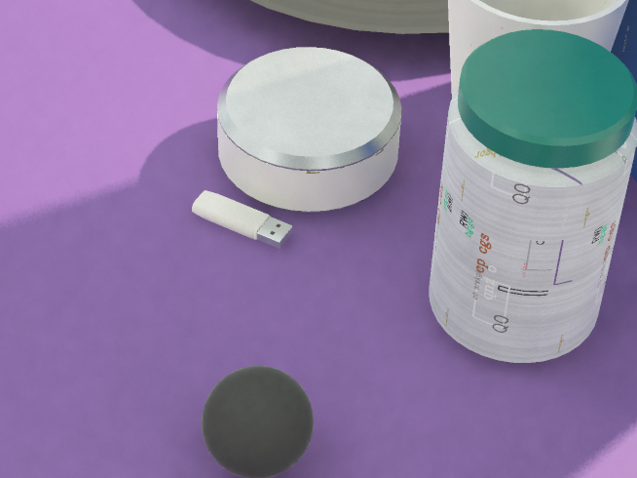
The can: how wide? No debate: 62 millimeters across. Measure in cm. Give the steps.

Real size ≈ 6.2 cm, as given
So the width is 6.2 cm.
